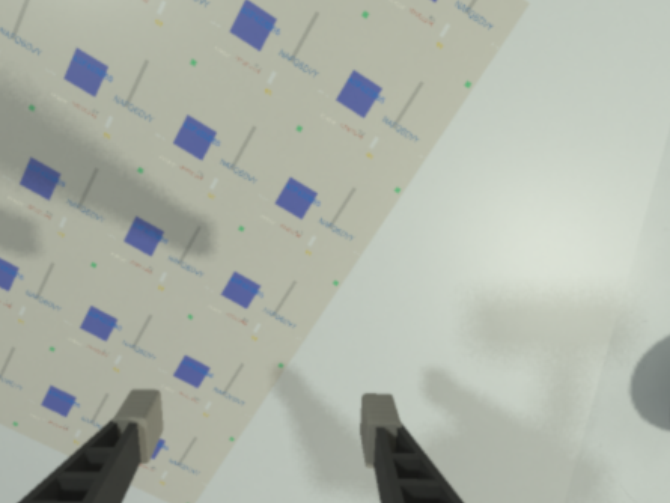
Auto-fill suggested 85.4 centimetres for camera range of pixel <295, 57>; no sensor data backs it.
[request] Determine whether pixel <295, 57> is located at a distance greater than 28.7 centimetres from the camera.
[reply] no
